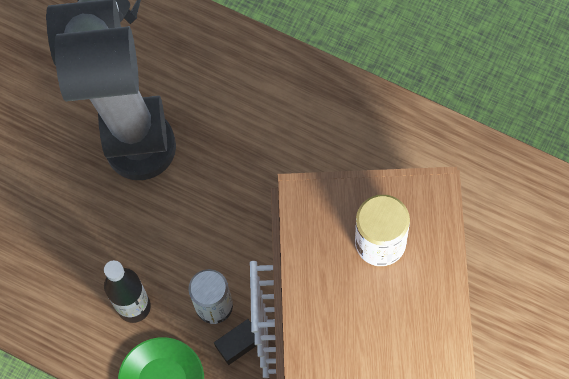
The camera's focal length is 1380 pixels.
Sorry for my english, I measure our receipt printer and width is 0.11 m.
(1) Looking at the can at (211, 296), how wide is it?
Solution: The can at (211, 296) measures 0.06 m across.
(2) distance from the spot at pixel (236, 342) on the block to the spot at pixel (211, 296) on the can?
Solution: The spot at pixel (236, 342) on the block and the spot at pixel (211, 296) on the can are 0.11 m apart.
